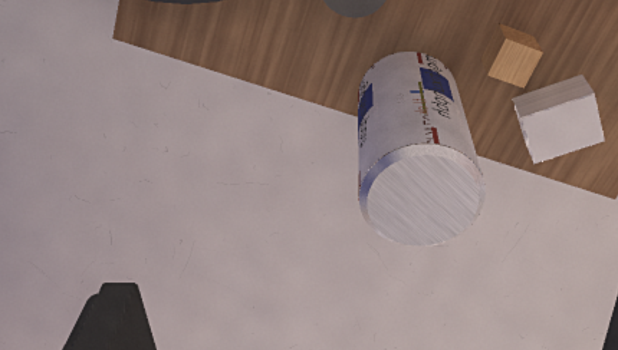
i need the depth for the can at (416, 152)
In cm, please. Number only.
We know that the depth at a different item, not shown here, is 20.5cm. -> 32.3
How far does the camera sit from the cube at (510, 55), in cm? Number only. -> 39.1
